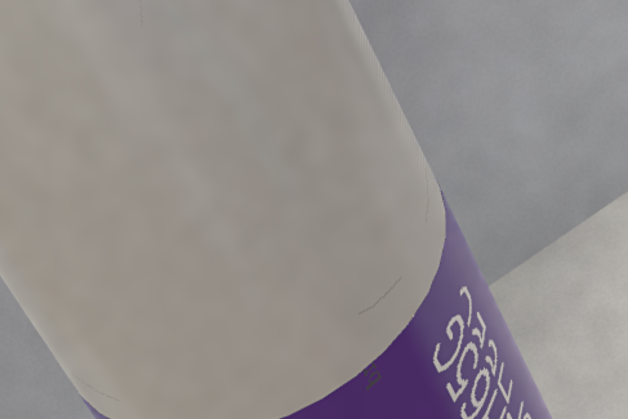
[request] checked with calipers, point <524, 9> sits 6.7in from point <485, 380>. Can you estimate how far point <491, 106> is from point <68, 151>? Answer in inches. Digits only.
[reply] 10.1
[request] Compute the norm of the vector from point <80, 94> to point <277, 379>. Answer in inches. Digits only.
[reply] 3.1
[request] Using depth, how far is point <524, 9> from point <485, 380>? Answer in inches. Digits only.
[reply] 6.7
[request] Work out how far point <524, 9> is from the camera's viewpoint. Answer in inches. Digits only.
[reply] 27.3
